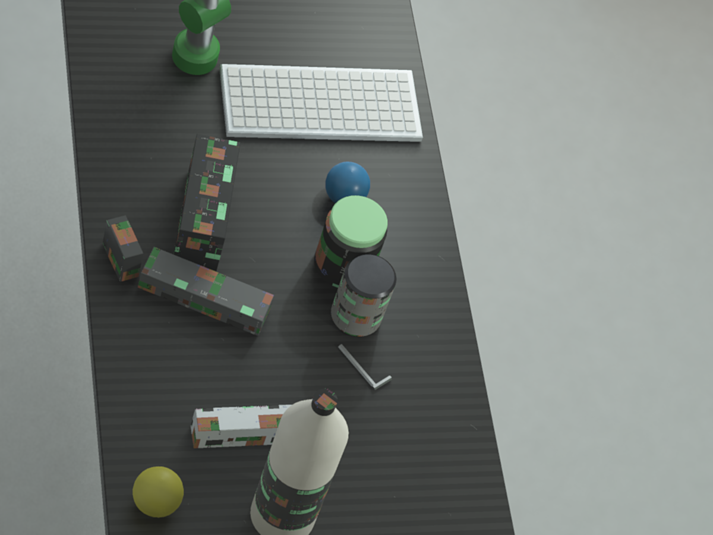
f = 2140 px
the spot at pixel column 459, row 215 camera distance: 4.21 metres
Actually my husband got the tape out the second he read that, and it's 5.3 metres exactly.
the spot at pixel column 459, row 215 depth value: 5.3 metres
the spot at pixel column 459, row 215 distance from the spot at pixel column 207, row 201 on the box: 1.58 metres
